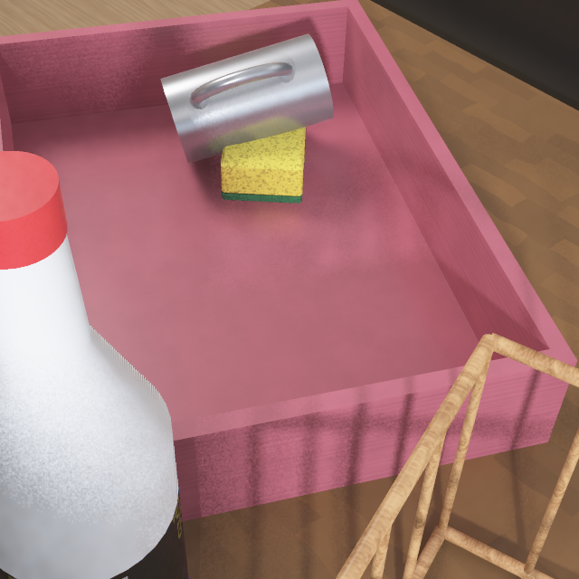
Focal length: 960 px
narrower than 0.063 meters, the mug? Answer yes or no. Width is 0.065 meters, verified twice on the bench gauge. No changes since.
No.

